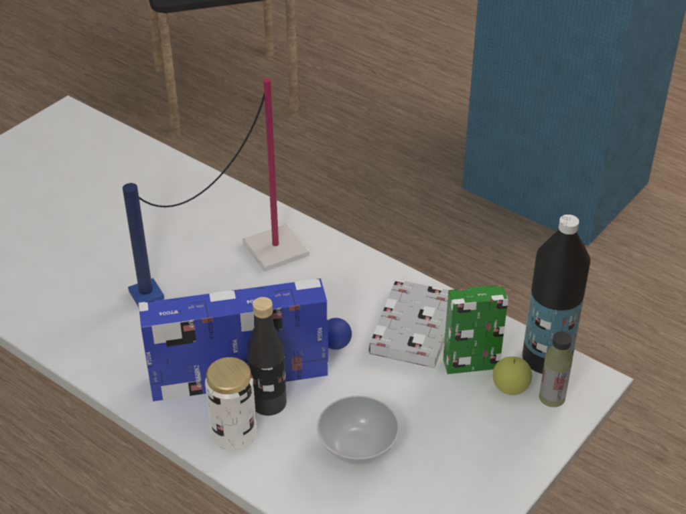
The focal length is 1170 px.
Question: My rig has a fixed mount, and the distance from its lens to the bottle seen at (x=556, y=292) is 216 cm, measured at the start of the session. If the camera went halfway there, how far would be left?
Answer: 108 cm.

